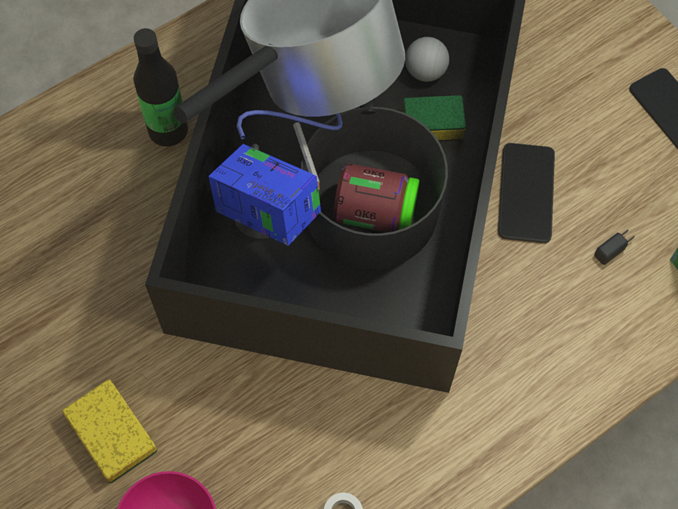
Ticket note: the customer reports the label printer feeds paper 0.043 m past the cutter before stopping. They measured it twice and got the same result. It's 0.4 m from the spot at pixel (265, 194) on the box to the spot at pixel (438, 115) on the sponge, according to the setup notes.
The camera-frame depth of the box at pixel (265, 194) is 1.6 m.
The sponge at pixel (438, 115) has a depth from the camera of 1.9 m.
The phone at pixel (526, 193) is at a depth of 1.8 m.
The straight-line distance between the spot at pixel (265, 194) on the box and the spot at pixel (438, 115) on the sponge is 0.4 m.
